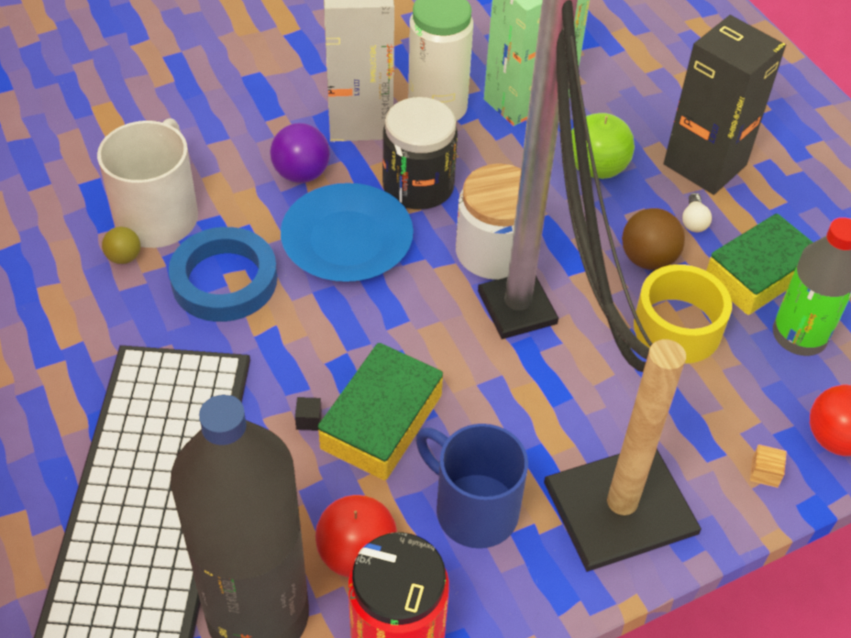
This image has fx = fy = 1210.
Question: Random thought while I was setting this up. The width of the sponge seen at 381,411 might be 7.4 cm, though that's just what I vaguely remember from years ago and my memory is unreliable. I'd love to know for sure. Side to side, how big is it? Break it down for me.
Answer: Depth ≈ 114.2 cm
Opposite edges: (346, 387), (416, 433)
Size in the image = √((416 - 346)² + (433 - 387)²) = 84 px
True size = depth × size in the image / focal length = 114.2 × 84 / 1210 = 7.9 cm
